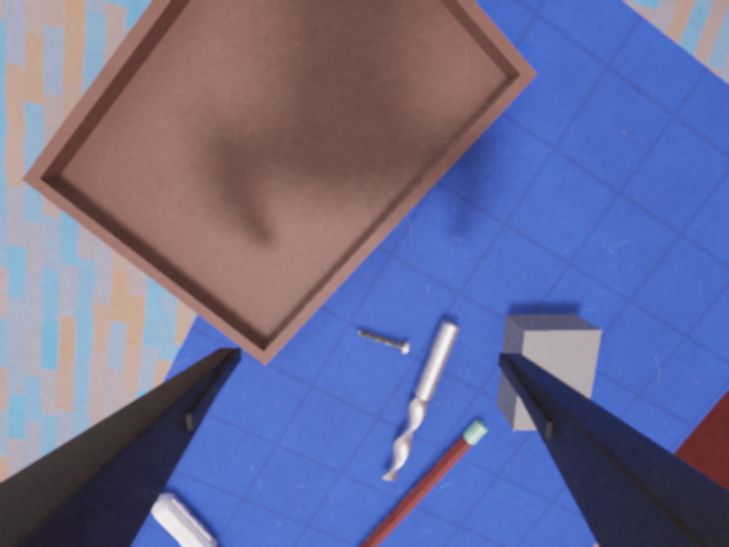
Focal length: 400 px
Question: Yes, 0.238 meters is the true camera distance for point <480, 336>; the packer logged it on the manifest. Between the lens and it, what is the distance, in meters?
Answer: 0.238

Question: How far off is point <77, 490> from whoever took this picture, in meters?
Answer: 0.066

